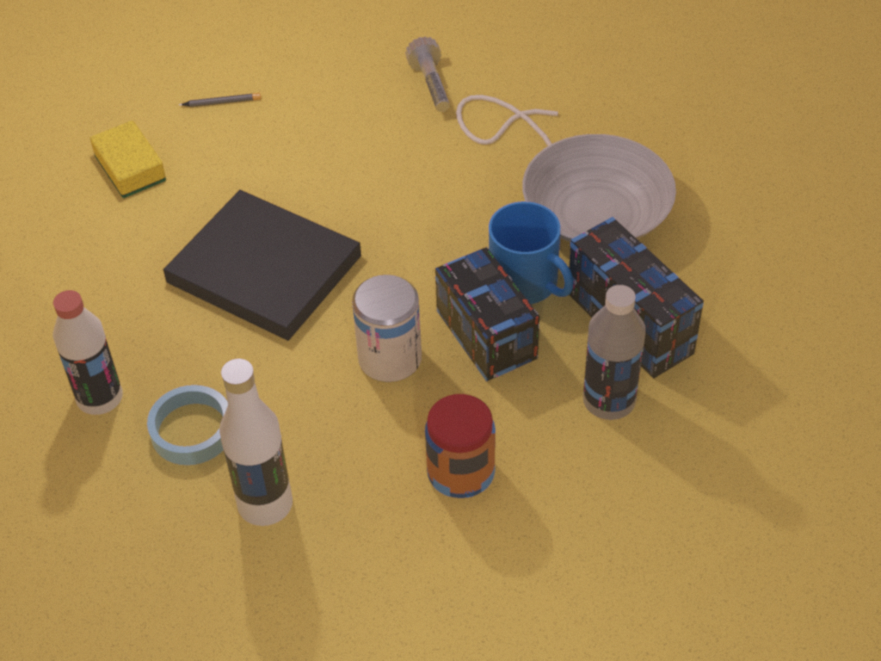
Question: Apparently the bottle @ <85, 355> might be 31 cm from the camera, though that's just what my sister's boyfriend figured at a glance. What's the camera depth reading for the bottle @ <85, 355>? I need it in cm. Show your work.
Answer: True size ≈ 5.2 cm
Edges: (61, 359), (107, 344)
Apparent size = sqrt((107 - 61)^2 + (359 - 344)^2) = 48 px
Focal length ≈ 1470 px
Distance from the camera = focal length * true size / apparent size = 1470 * 5.2 / 48 = 159.2 cm
